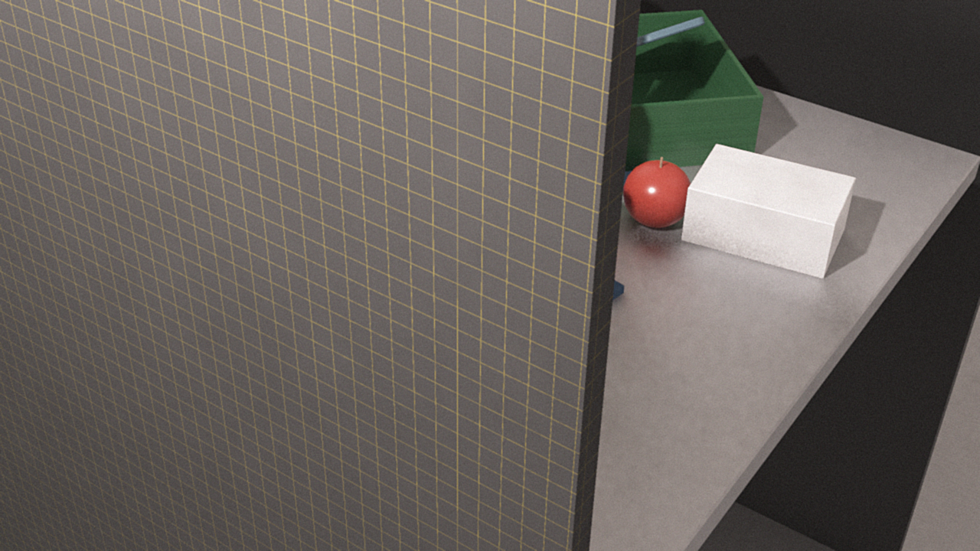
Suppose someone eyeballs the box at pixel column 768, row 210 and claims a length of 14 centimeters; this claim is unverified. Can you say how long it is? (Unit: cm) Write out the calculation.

Distance from the camera ≈ 115.0 cm
Endpoints: (688, 190), (844, 229)
Span in the image = √((844 - 688)² + (229 - 190)²) = 161 px
Focal length ≈ 1270 px
Real span = distance from the camera · span in the image / focal length = 115.0 · 161 / 1270 = 14.6 cm
